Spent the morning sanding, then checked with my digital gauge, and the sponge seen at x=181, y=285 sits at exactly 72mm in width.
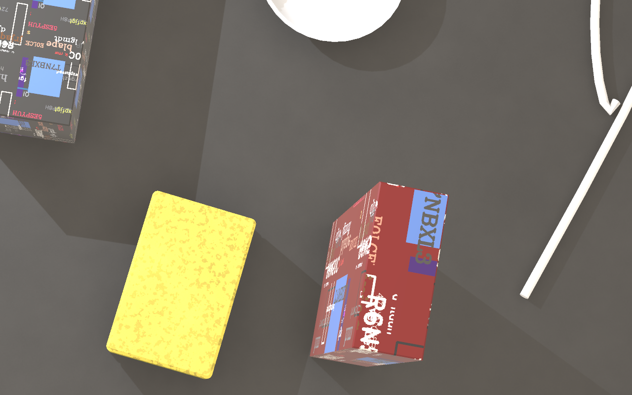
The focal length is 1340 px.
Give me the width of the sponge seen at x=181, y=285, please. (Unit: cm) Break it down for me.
True size = 7.2 cm, as given
There's nothing to calculate: the width is 7.2 cm.
